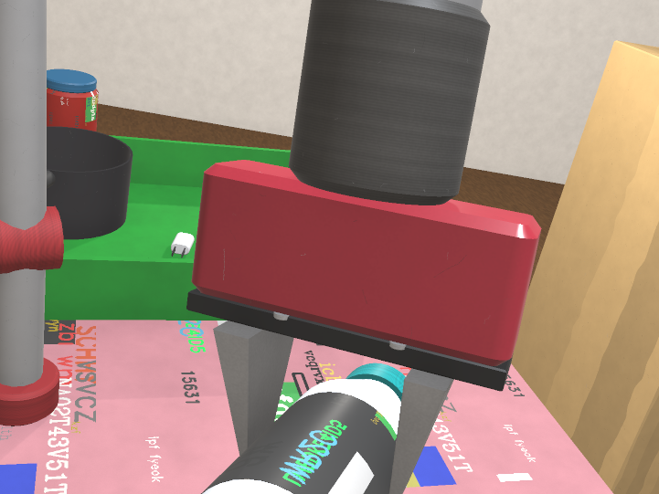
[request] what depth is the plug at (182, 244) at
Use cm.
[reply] Estimated at 99.2 cm.
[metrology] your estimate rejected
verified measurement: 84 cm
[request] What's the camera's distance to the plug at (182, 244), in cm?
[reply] It's 84 cm away.
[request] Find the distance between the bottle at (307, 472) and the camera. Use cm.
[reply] It's 15.7 cm away.
